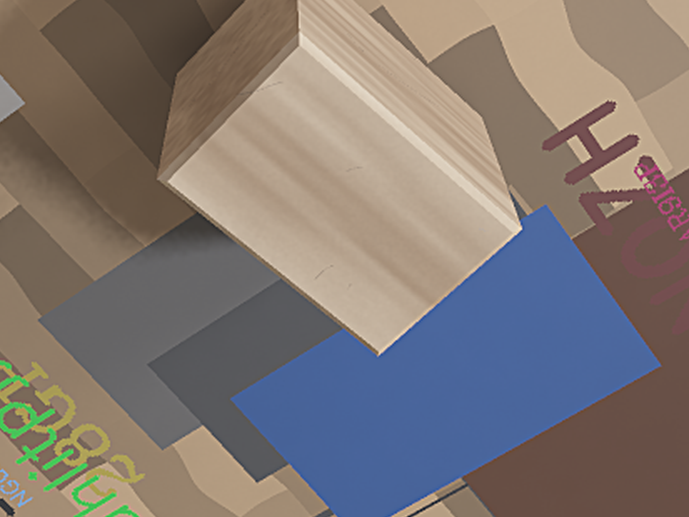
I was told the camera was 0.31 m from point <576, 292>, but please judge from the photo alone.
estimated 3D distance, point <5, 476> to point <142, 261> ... 0.06 m
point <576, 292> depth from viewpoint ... 0.24 m
